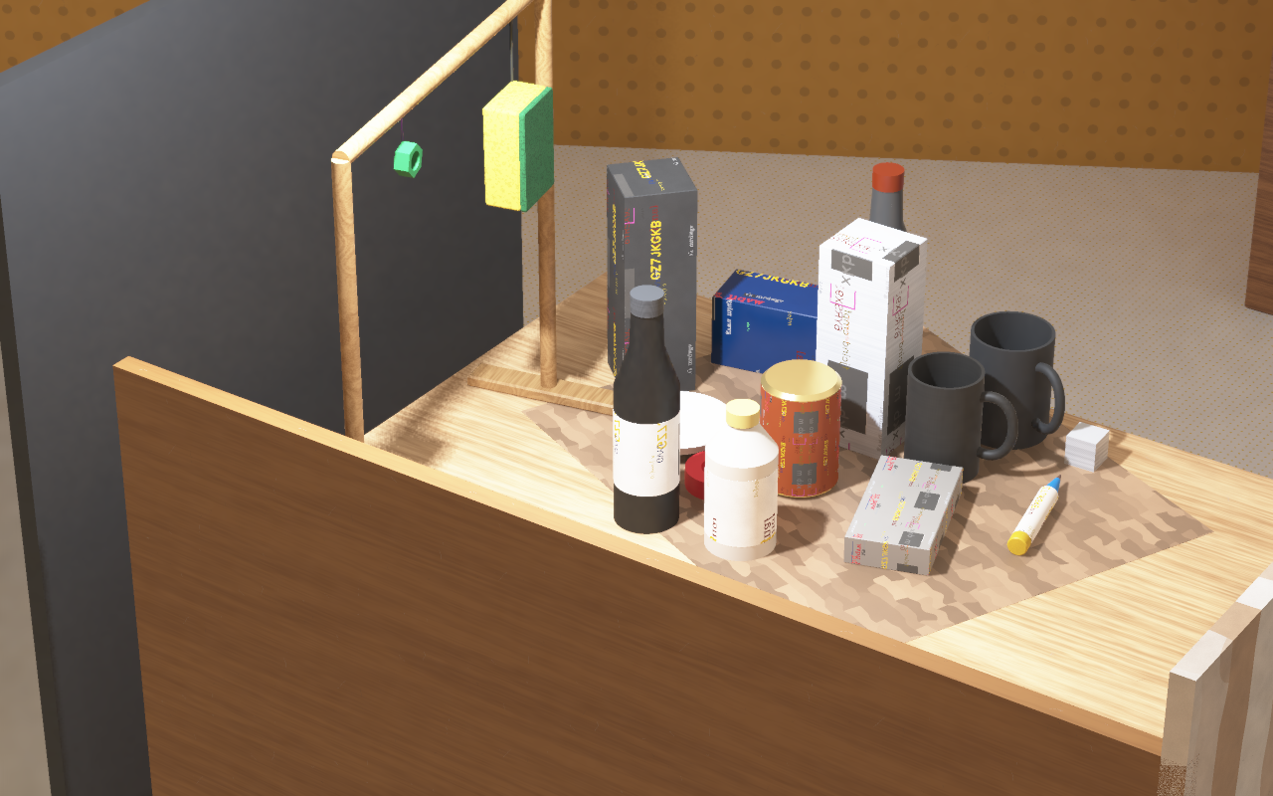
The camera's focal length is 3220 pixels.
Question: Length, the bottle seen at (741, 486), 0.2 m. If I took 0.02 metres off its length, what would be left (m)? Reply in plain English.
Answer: That comes to 0.18 metres.

